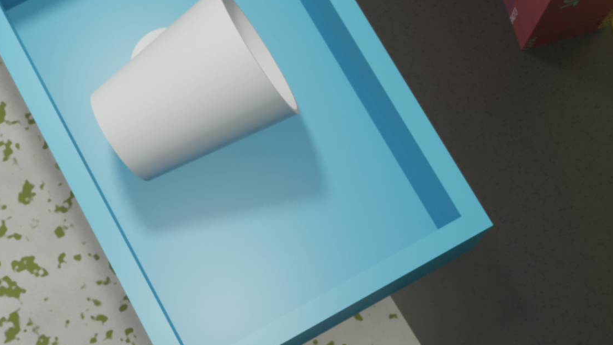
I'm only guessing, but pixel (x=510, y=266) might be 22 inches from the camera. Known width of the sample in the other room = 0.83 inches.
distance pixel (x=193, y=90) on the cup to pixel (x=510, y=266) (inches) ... 9
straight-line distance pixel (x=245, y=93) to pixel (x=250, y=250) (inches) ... 5
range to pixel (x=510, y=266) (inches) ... 29
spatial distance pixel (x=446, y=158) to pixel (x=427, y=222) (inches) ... 3
